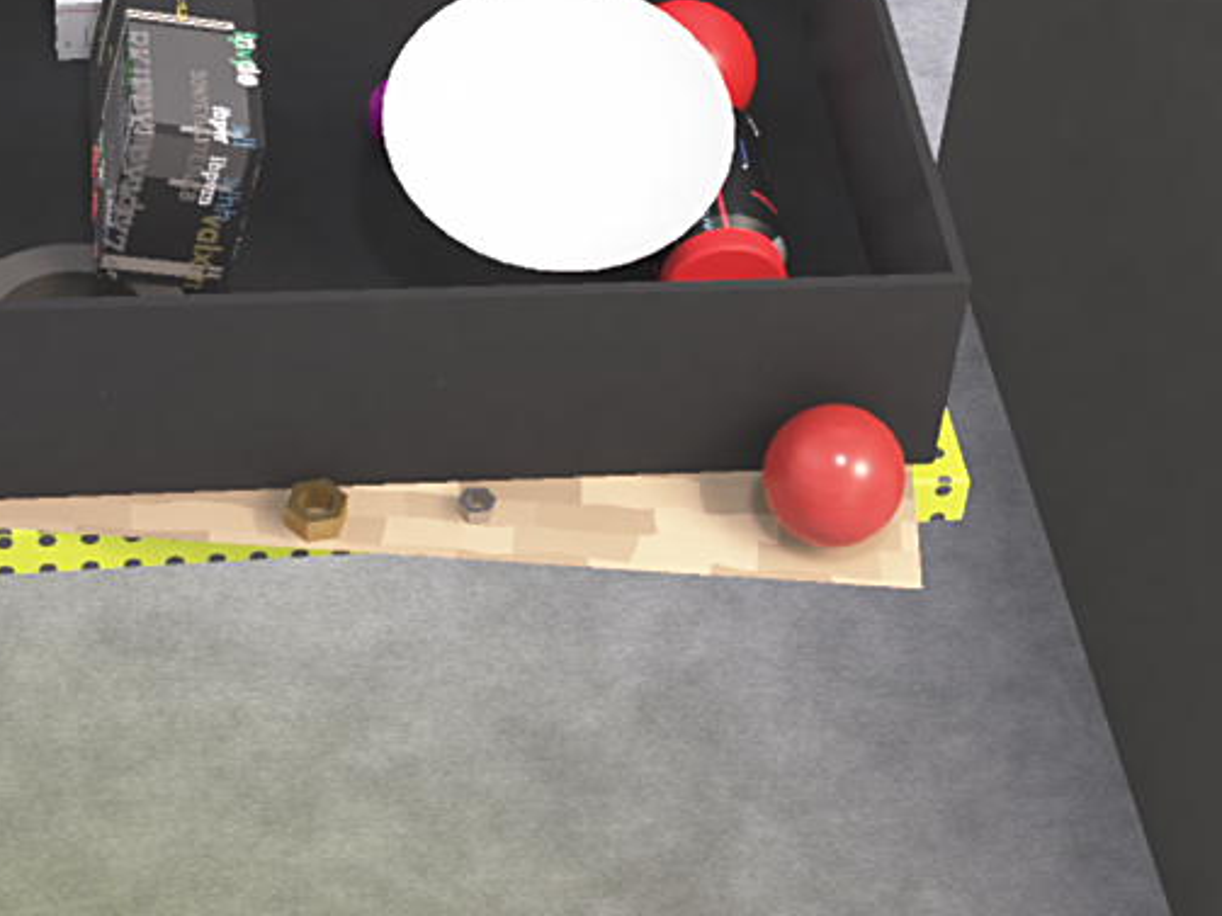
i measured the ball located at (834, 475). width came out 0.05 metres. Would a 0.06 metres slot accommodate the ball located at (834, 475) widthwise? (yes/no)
Yes.
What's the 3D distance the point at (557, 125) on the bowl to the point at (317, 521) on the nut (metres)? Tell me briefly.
Straight line: 0.2 metres.
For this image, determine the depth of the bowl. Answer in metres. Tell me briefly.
Depth: 1.34 metres.
